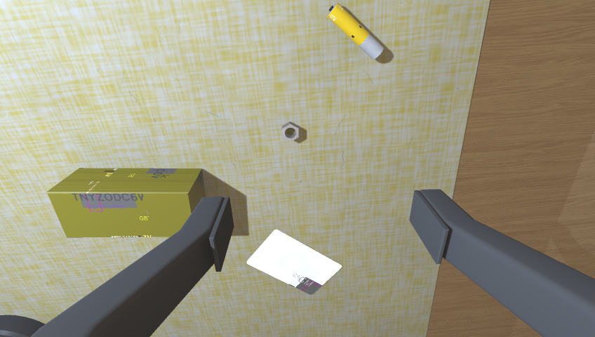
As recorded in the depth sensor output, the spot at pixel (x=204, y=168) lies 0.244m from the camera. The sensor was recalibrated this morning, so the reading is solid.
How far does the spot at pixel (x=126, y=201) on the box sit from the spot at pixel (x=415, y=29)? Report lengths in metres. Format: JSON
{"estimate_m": 0.241}
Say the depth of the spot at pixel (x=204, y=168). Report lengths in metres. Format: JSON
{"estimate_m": 0.244}
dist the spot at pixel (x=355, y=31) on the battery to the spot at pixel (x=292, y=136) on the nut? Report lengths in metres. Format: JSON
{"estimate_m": 0.087}
